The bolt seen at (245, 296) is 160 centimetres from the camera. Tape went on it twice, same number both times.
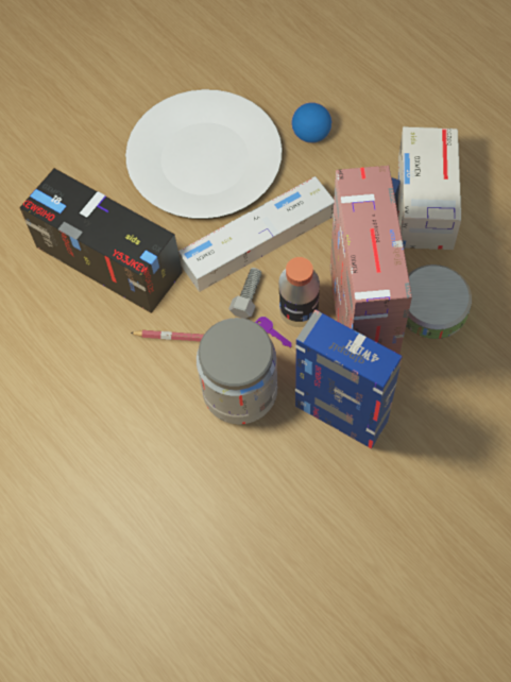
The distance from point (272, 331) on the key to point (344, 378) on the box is 26.5 centimetres.
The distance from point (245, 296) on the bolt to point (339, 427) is 24.6 centimetres.
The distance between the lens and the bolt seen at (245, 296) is 160 centimetres.
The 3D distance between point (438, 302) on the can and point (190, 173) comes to 46 centimetres.
